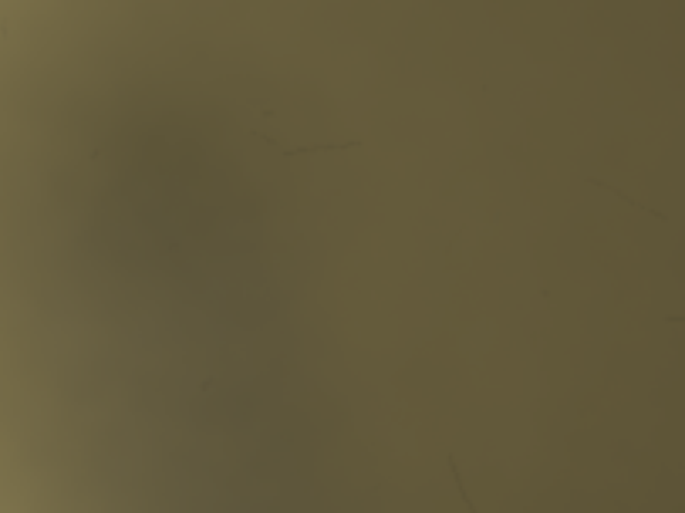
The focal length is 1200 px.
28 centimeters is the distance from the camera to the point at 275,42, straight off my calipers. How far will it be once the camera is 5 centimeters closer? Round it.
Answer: 23 centimeters
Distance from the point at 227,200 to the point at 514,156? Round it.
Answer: ~7 centimeters
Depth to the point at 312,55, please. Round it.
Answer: ~28 centimeters
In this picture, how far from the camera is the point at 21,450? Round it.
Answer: ~29 centimeters
